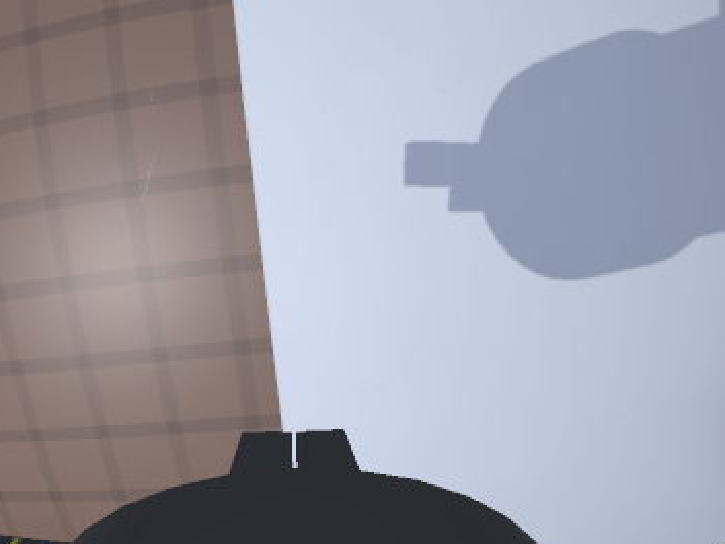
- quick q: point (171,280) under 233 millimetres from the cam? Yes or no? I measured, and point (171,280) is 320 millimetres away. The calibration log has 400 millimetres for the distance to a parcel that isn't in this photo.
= No.
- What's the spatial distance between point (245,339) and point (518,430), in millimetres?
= 189
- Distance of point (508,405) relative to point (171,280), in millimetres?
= 224
